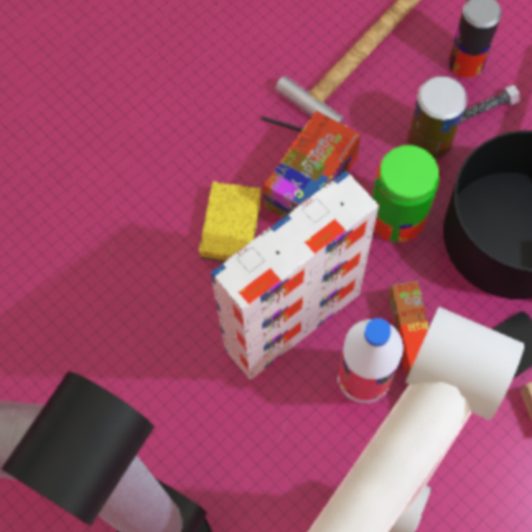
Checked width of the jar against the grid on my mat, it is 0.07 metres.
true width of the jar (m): 0.07
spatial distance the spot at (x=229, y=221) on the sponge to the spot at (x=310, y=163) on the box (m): 0.13
